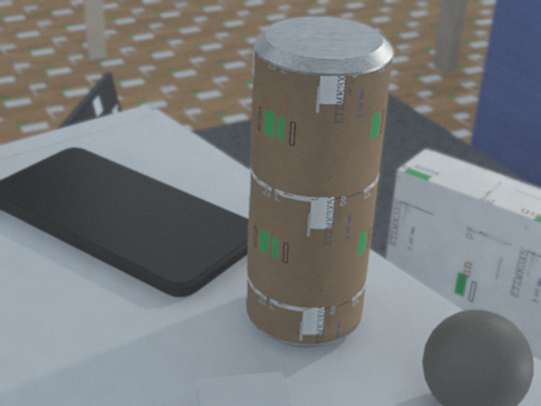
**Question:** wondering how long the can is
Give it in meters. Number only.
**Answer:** 0.138

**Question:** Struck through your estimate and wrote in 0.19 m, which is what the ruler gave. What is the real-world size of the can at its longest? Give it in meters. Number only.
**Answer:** 0.19

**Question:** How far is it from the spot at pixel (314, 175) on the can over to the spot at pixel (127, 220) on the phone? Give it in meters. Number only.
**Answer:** 0.204

